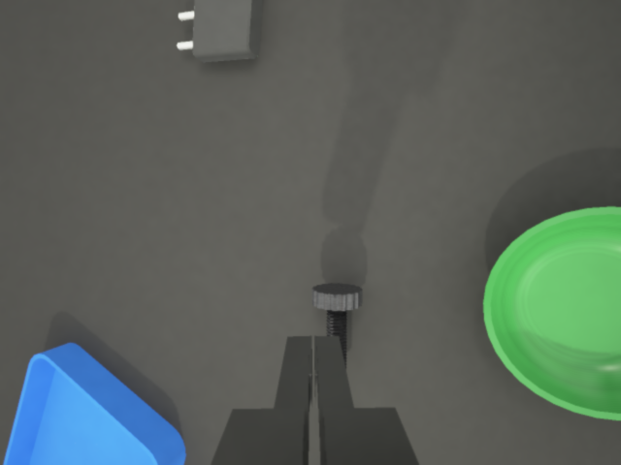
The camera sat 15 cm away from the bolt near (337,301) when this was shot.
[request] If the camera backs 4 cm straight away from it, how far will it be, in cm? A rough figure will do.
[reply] 19 cm
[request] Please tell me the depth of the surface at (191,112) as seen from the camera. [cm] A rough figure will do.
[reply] 20 cm
